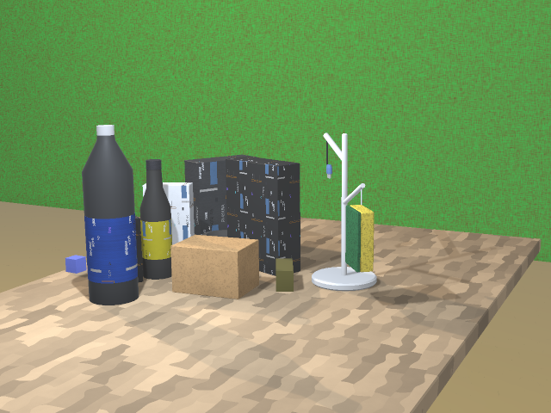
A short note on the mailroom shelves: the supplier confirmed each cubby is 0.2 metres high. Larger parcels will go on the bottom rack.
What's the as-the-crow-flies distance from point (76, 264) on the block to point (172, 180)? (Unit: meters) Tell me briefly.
Between point (76, 264) on the block and point (172, 180), the distance is 3.9 metres.
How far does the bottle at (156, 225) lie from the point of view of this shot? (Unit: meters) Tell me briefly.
Seen from the camera, the bottle at (156, 225) lies at a depth of 1.5 metres.
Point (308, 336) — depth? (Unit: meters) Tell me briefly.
In camera coordinates, point (308, 336) has a depth of 1.2 metres.
